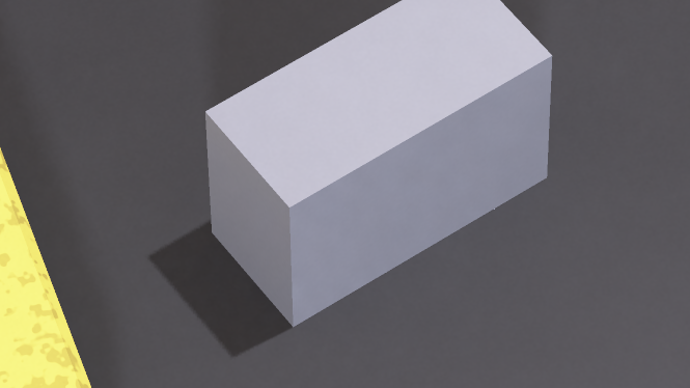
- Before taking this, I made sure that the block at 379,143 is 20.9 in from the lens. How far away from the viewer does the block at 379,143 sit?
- 20.9 in
